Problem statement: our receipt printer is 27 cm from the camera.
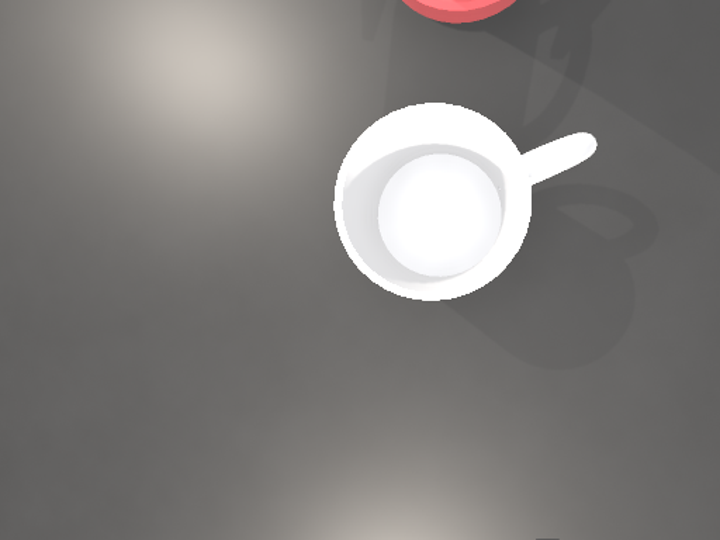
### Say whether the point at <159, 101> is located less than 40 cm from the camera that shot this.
Yes

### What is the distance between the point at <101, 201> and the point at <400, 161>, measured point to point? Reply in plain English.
They're about 19 cm apart.

